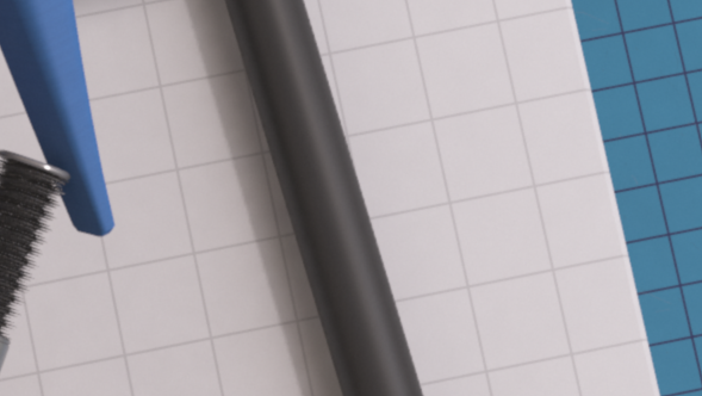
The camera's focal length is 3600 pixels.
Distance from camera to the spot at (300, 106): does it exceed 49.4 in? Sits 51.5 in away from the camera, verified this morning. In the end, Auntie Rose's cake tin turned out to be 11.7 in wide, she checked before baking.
Yes.
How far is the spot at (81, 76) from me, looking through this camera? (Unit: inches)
The camera is 39.4 in from the spot at (81, 76).
